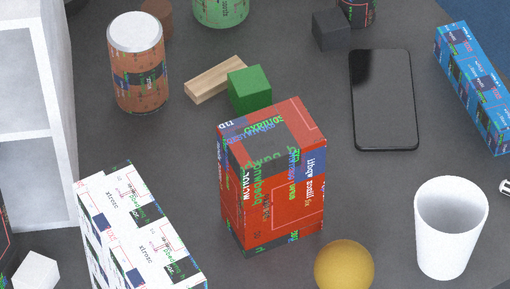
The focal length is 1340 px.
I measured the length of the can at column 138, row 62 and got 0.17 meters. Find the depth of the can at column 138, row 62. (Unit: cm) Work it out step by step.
Real size: about 17.0 cm (from the question)
Endpoints: (132, 11), (142, 114)
Size in the image = sqrt((142 - 132)^2 + (114 - 11)^2) = 103 px
Distance from the camera = focal length * real size / size in the image = 1340 * 17.0 / 103 = 221.2 cm
